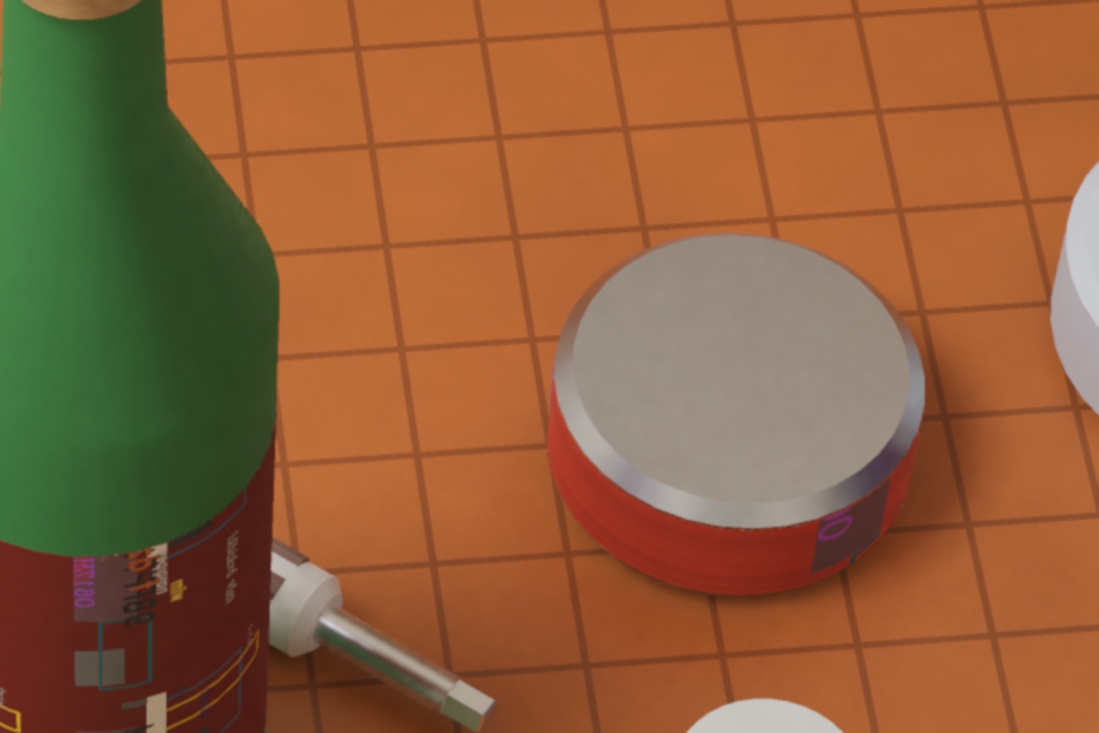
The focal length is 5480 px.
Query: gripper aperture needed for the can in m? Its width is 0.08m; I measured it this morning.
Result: 0.08
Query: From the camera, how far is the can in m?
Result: 1.19
